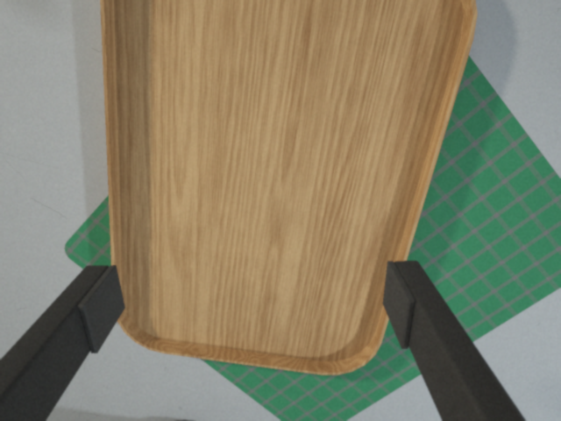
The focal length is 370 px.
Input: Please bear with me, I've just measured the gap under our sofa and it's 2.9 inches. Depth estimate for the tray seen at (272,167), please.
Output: 9 inches
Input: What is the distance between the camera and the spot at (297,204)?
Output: 9.3 inches
